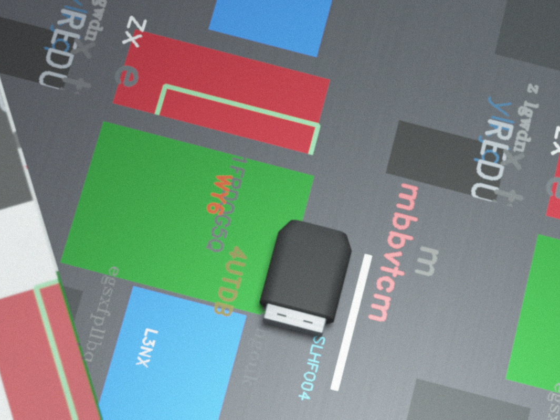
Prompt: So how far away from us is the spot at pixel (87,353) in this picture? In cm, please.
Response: 77

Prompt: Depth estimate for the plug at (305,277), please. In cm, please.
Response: 77

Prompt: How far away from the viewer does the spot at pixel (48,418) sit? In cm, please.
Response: 46

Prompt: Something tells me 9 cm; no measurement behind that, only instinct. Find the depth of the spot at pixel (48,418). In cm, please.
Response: 46

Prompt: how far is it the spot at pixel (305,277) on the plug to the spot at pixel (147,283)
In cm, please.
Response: 7

